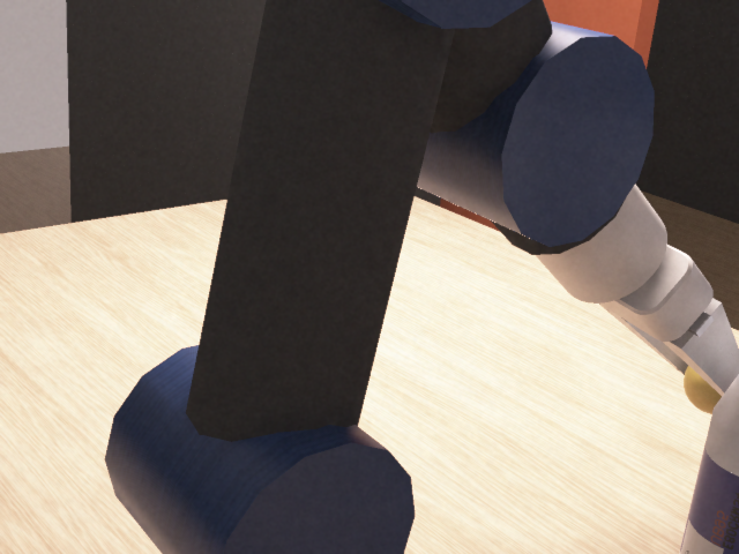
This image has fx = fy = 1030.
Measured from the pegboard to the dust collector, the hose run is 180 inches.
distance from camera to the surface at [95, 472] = 29 inches.
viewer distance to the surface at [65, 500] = 28 inches.
